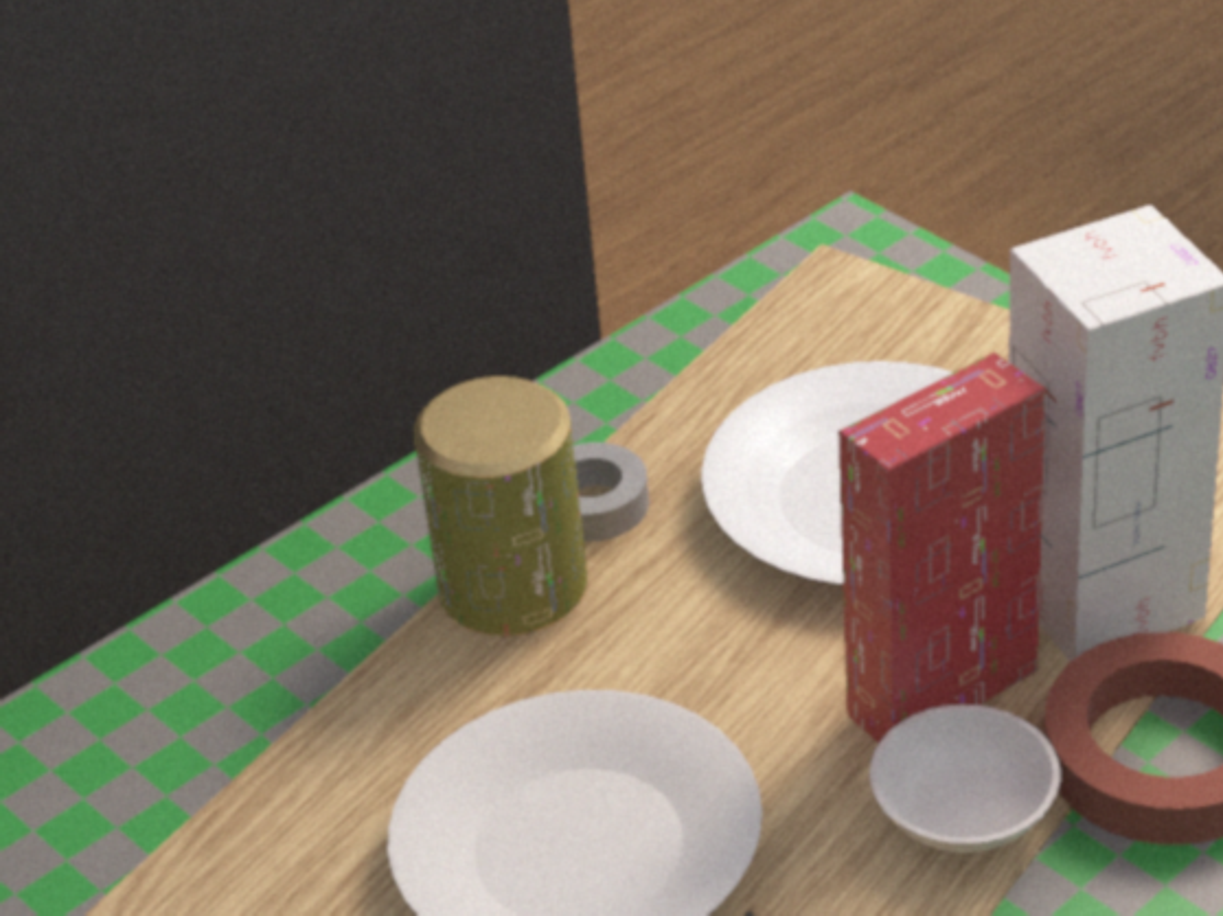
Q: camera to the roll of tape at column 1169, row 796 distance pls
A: 1.22 m
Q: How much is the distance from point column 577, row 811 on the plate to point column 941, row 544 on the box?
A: 0.21 m
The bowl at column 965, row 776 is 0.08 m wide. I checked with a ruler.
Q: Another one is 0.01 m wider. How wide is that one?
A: 0.09 m
